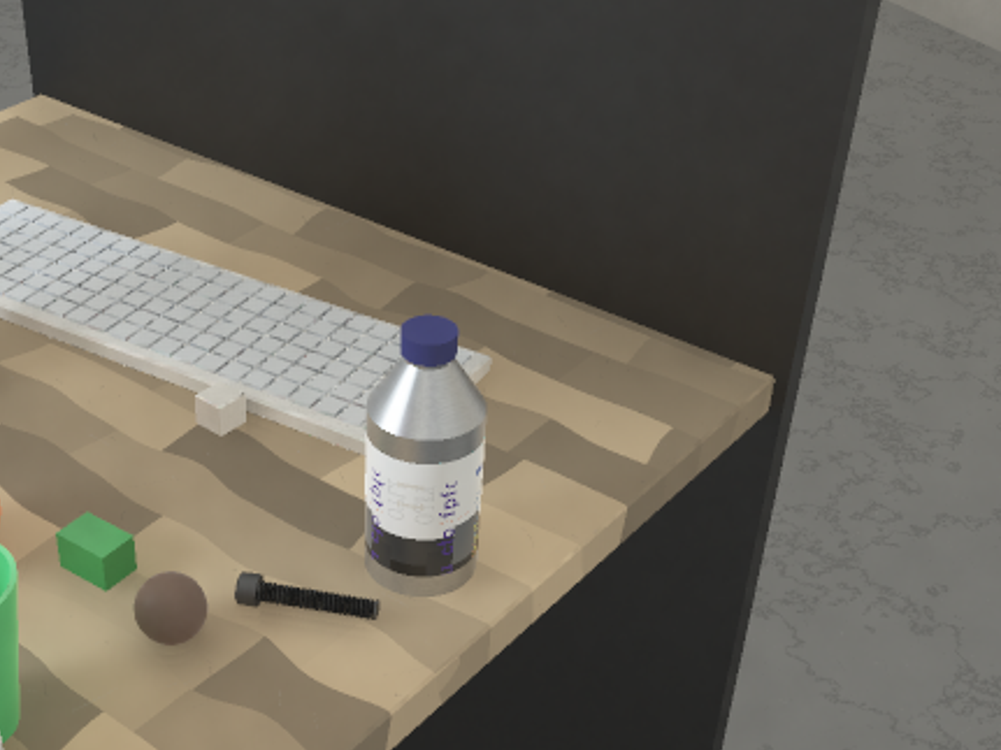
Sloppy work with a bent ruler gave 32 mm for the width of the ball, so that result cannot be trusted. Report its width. approx. 37 mm
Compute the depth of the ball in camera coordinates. approx. 827 mm
